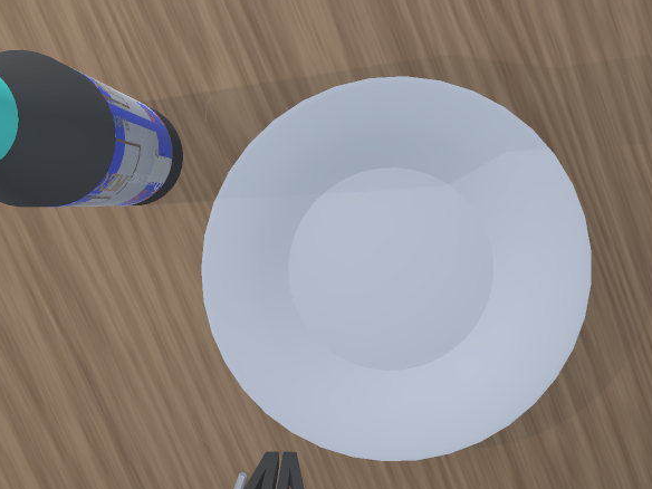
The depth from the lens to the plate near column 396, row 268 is 22.9 centimeters.
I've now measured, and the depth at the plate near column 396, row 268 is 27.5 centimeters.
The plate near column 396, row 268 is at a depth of 27.5 centimeters.
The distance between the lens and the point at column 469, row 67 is 26.8 centimeters.
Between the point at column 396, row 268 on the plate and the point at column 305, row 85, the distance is 12.2 centimeters.
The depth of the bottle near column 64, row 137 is 16.8 centimeters.
